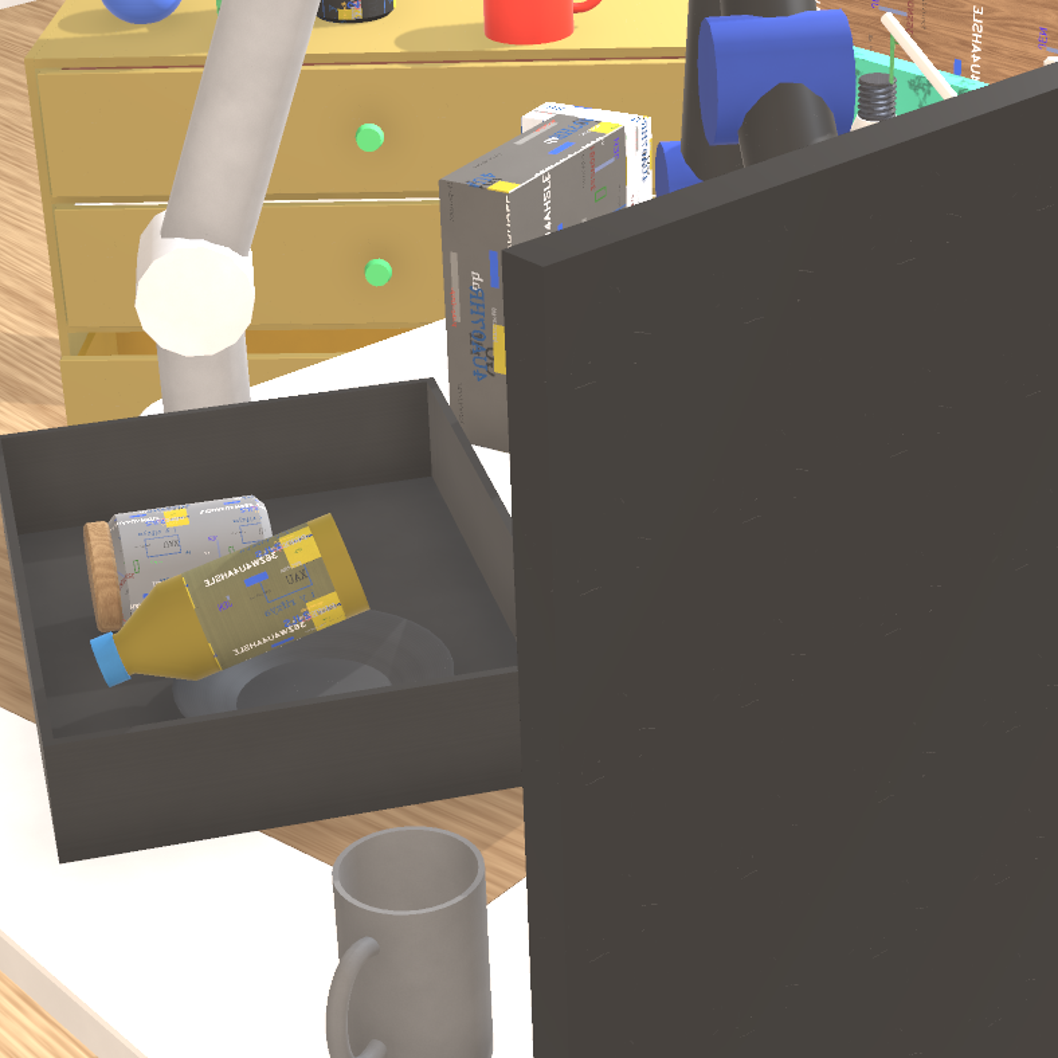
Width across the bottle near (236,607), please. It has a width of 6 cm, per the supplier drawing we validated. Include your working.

Actual span ≈ 6.0 cm (from the question)
Answer: 6.0 cm
